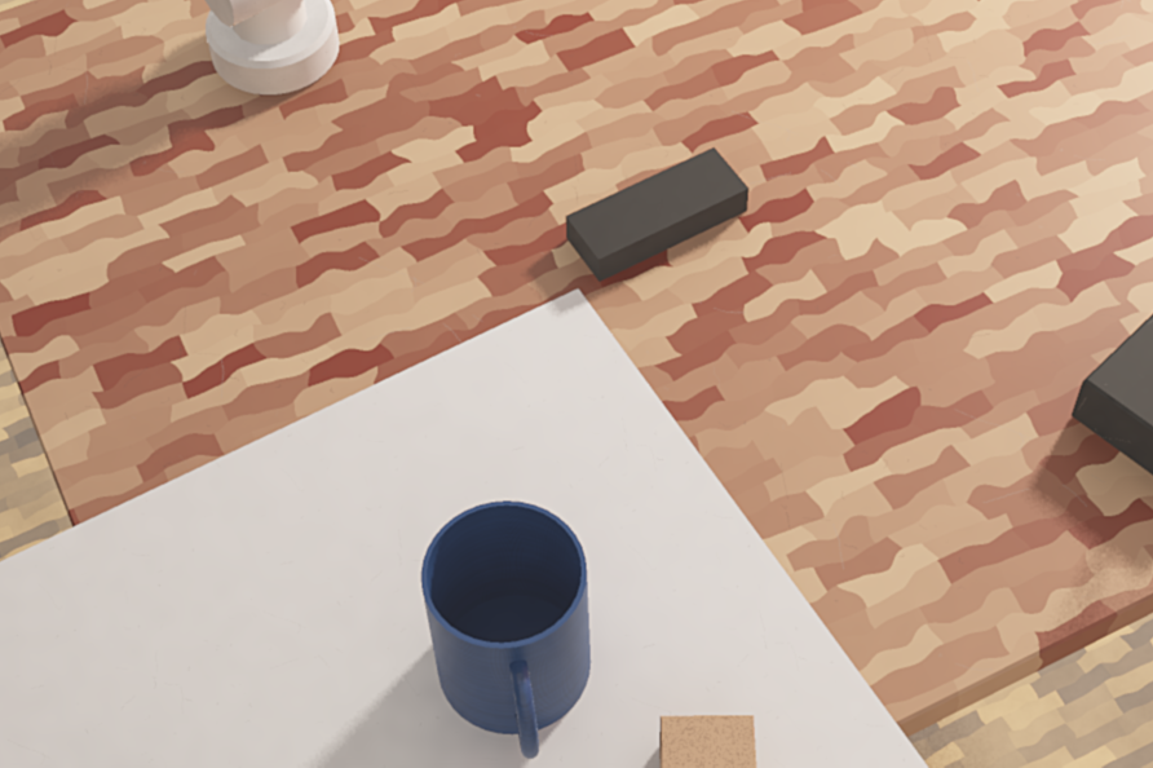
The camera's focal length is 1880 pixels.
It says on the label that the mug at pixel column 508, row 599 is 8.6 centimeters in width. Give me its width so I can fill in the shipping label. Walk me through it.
True size ≈ 8.6 cm, as given
There's nothing to calculate: the width is 8.6 cm.
